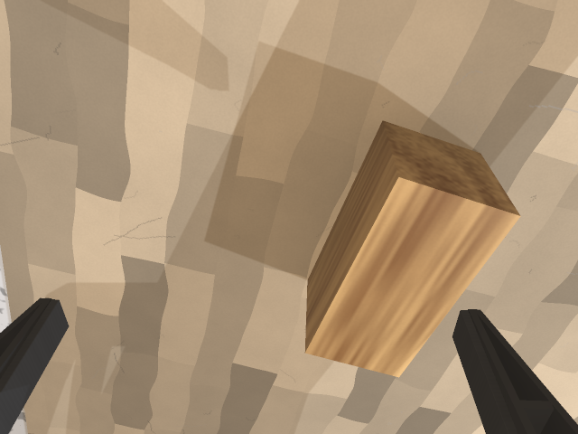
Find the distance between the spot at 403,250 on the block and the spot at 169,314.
135 millimetres.
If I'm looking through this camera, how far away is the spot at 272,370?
254 millimetres.
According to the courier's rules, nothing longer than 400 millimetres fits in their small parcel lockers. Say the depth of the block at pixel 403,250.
149 millimetres.
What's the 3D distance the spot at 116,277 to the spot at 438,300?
149 millimetres.
